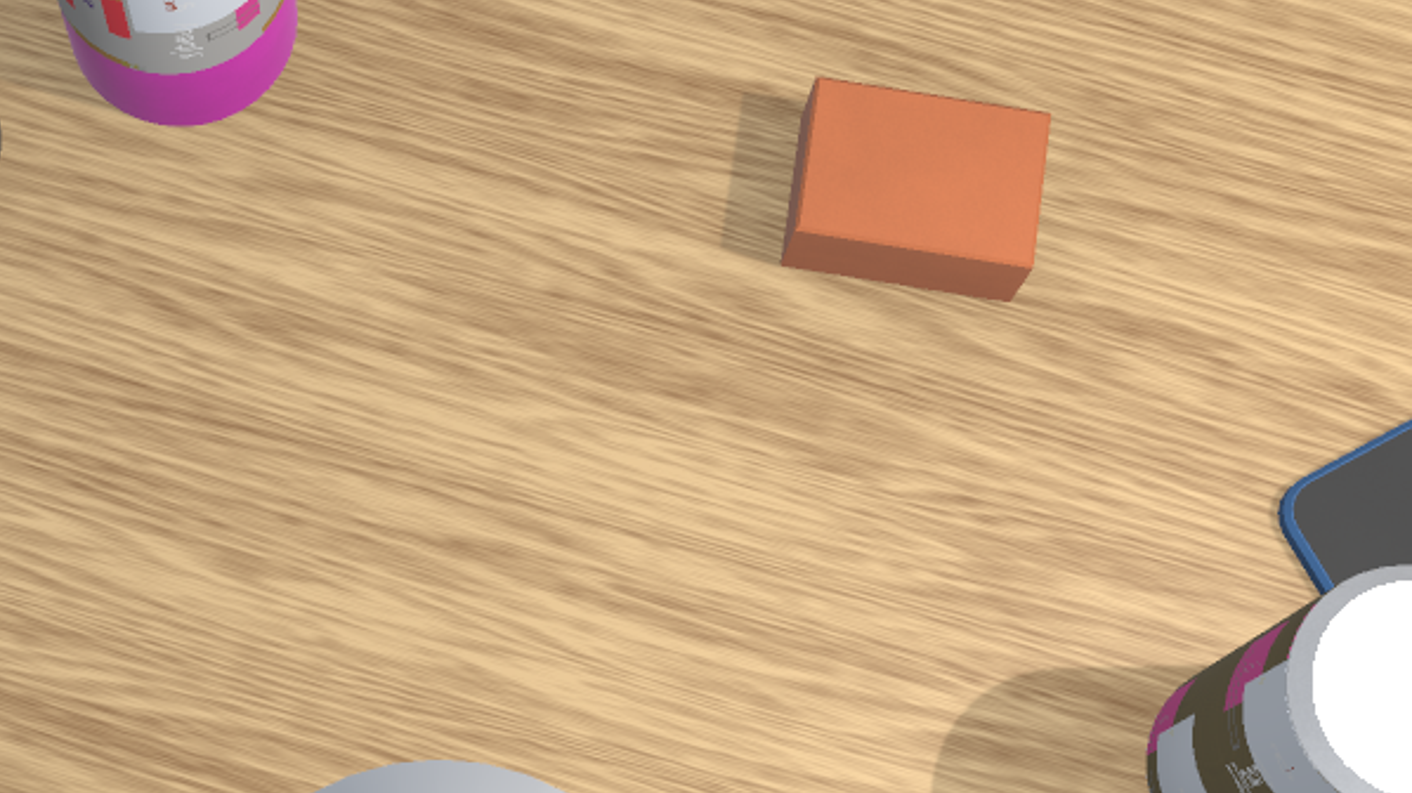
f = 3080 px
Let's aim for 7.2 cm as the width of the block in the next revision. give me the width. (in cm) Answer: 6.1
